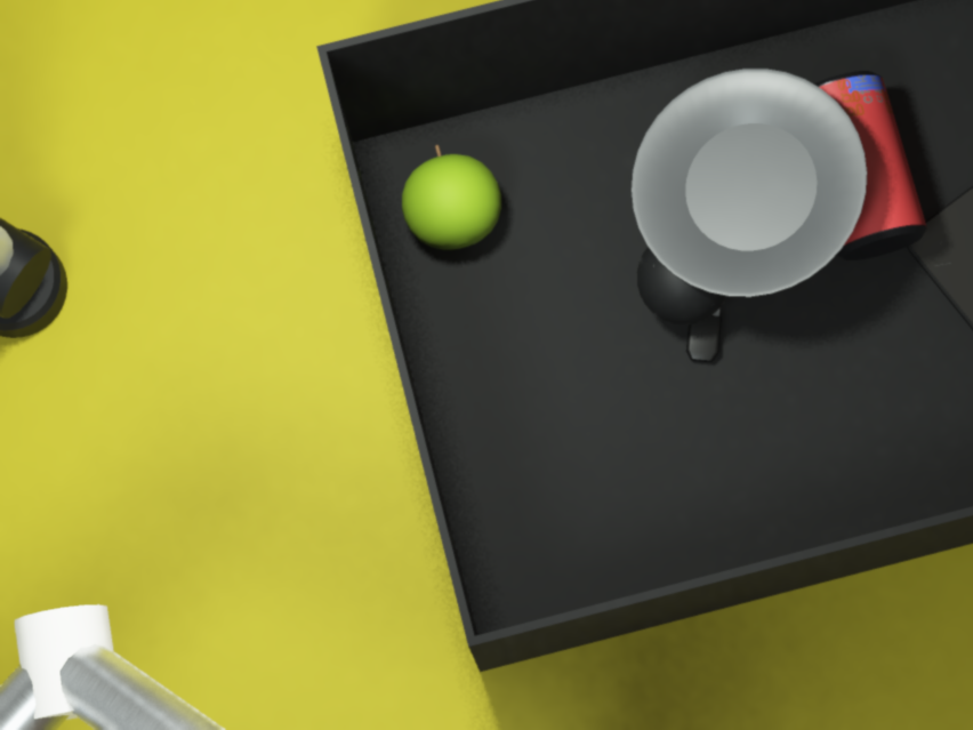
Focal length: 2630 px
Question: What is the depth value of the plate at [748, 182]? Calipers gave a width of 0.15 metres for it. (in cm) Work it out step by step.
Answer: Physical size ≈ 15.0 cm (your figure)
Edges: (665, 265), (832, 98)
Size in pixels = √((832 − 665)² + (265 − 98)²) = 236 px
Distance from the camera = focal length × physical size / size in pixels = 2630 × 15.0 / 236 = 167.2 cm
